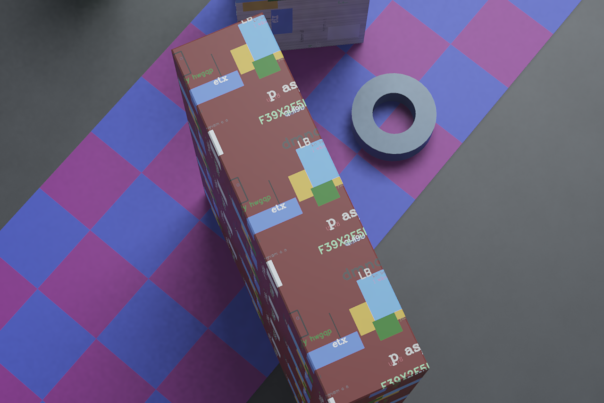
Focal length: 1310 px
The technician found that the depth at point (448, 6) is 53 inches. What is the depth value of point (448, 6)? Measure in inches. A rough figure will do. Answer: 53 inches.
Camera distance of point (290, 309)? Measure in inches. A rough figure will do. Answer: 34 inches.
